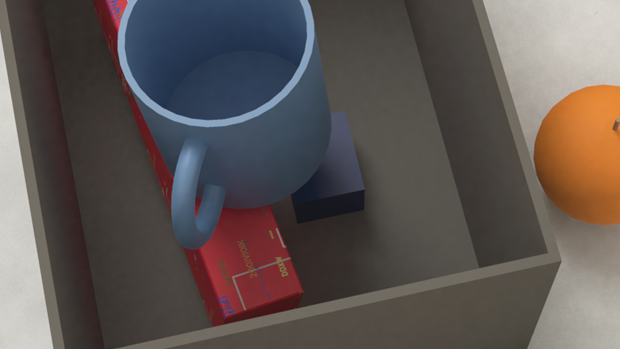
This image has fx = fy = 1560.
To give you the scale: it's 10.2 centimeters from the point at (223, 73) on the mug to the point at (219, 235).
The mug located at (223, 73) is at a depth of 96.2 centimeters.
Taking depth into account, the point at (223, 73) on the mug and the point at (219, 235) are 10.2 centimeters apart.
